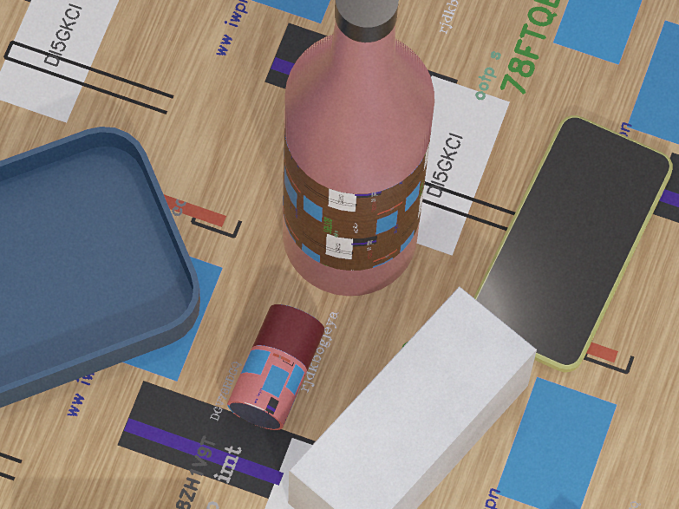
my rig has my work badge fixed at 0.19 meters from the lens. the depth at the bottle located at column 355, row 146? approximately 1.59 meters
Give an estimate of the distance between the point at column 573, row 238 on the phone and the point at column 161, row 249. approximately 0.23 meters
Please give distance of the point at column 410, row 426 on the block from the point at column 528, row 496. approximately 0.09 meters
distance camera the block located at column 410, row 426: approximately 1.68 meters
